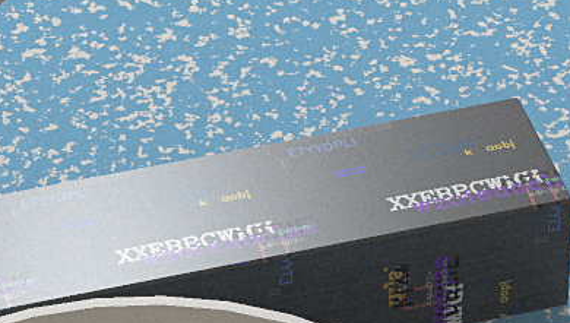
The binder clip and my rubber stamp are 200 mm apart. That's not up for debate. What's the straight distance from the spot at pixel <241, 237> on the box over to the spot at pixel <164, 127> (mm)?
100 mm
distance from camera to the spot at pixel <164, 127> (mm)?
859 mm
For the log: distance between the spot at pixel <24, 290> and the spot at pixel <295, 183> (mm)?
78 mm
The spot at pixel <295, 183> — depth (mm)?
782 mm
